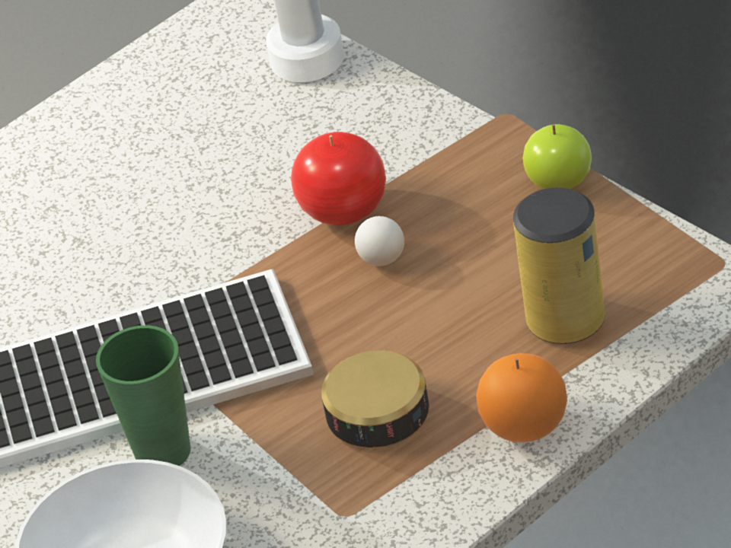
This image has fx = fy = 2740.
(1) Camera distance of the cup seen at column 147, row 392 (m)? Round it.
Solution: 2.2m
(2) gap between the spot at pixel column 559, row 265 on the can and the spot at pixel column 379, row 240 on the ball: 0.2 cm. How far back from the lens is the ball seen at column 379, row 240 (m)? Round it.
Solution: 2.3m
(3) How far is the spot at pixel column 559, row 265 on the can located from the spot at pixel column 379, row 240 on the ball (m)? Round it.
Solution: Roughly 0.2m. The 0.2 cm figure must have the wrong number or unit.
